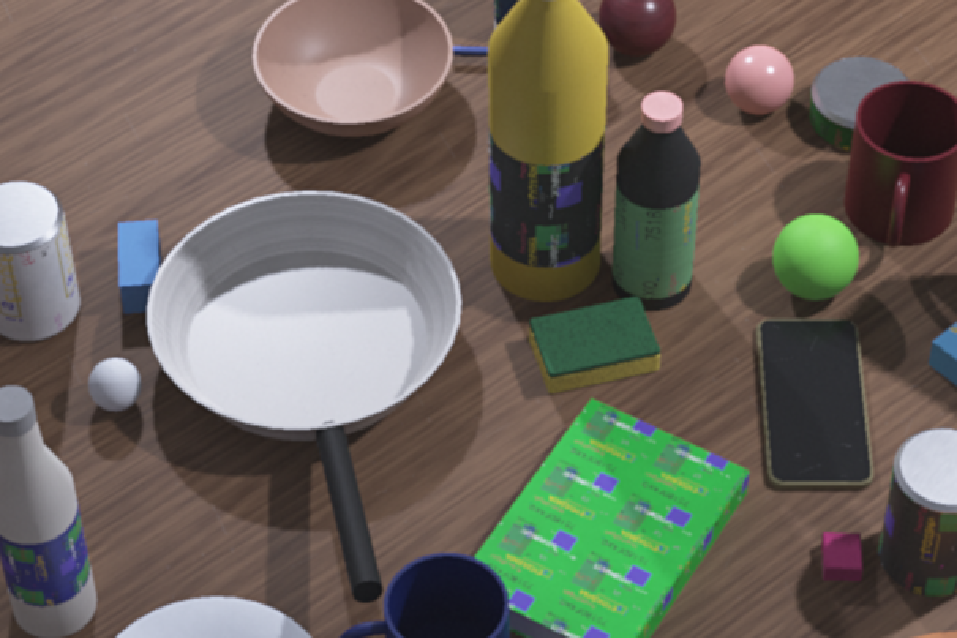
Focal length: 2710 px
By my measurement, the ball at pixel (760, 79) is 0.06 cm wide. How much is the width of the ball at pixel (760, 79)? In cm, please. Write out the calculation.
0.06 cm can't be right, so I'll go by the picture.
Distance ≈ 223.3 cm
Edges: (725, 79), (793, 79)
Apparent span = 793 − 725 = 68 px
Actual span = distance × apparent span ÷ focal length = 223.3 × 68 ÷ 2710 = 5.6 cm
